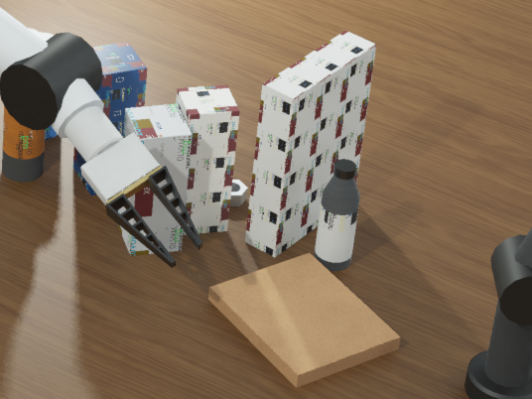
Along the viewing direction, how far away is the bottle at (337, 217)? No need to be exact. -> 3m
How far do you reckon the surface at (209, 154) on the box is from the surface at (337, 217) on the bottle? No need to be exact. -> 0.2m
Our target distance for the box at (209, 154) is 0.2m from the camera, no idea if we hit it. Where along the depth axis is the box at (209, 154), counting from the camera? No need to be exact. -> 3m
